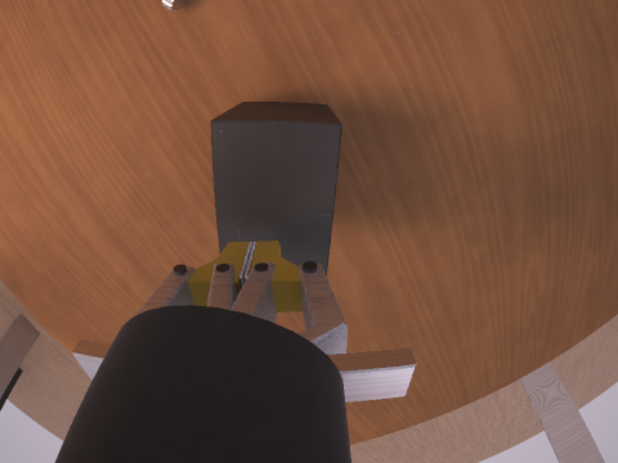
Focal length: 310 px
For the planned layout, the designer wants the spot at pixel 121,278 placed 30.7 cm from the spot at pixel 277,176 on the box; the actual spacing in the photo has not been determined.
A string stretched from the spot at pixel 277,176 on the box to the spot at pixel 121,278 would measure 20.1 cm.
